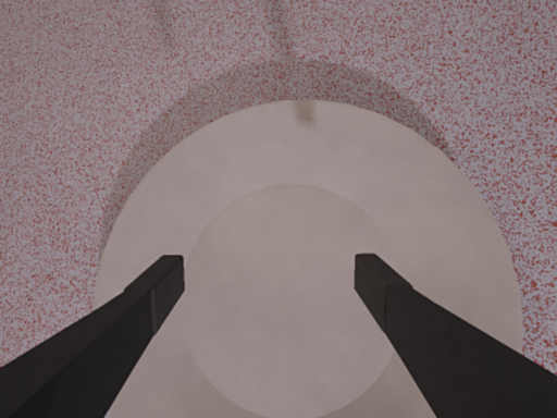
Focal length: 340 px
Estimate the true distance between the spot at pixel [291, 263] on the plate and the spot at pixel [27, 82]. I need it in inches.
12.6 inches

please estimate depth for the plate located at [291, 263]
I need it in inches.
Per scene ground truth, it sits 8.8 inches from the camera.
8.8 inches

